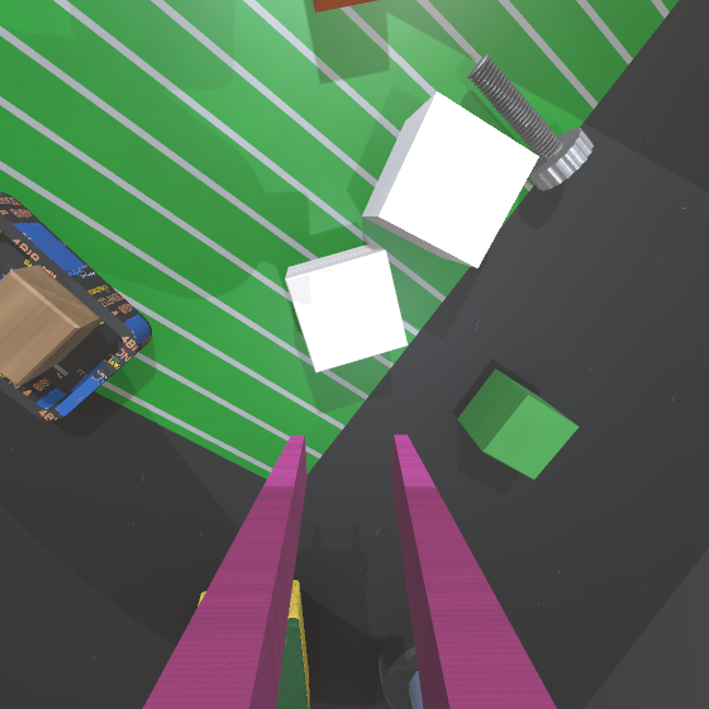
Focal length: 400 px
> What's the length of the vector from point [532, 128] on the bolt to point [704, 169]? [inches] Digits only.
4.7
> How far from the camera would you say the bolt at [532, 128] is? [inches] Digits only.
7.3
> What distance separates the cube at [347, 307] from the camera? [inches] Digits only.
6.9
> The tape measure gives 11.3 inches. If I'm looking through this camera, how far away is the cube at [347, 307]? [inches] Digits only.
11.3
